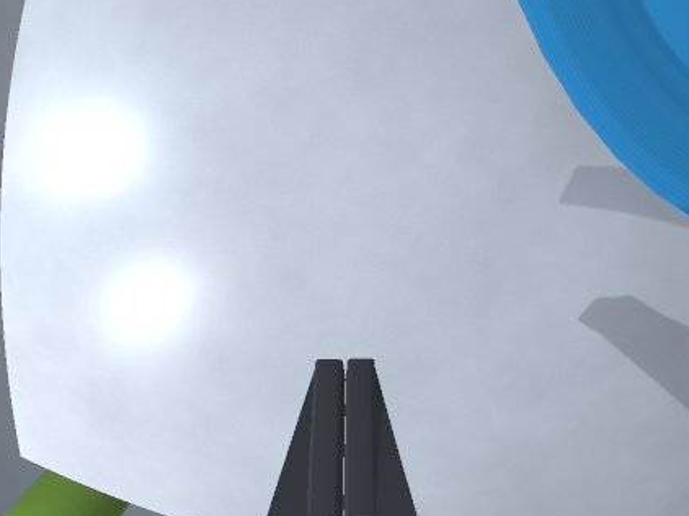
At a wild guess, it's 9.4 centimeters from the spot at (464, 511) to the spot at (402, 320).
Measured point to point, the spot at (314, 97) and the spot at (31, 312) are 17 centimeters apart.
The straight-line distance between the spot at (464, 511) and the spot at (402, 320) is 10.2 centimeters.
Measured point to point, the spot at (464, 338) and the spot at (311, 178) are 8.5 centimeters apart.
